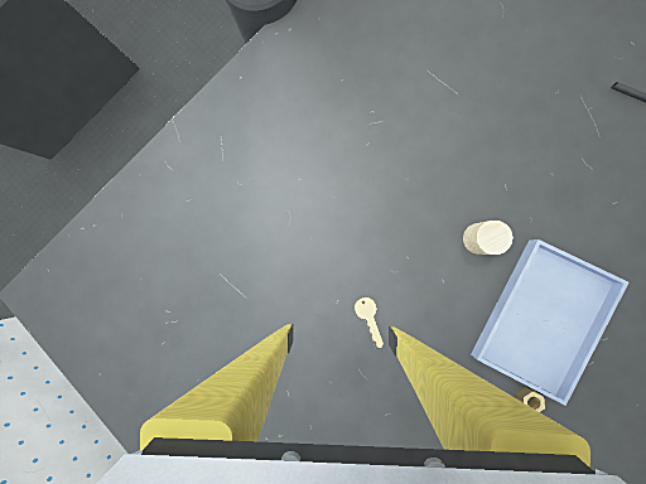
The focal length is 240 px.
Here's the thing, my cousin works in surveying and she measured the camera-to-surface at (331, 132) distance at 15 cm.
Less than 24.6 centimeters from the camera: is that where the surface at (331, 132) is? yep
